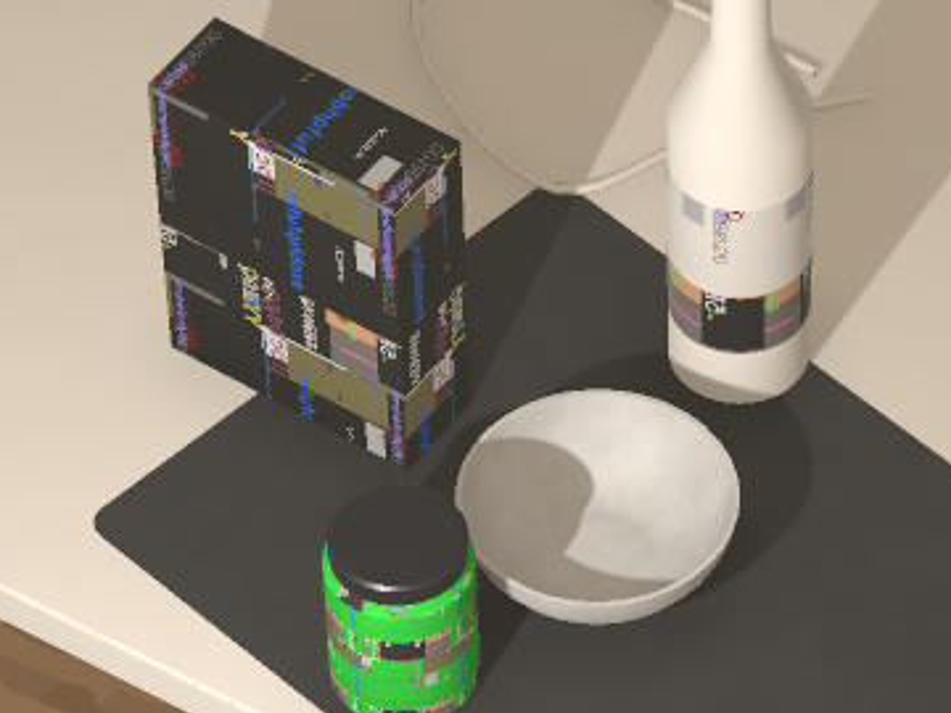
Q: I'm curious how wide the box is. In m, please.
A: about 0.18 metres
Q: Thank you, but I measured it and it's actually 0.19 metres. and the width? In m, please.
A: 0.19 metres
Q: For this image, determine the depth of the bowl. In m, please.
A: about 3.82 metres
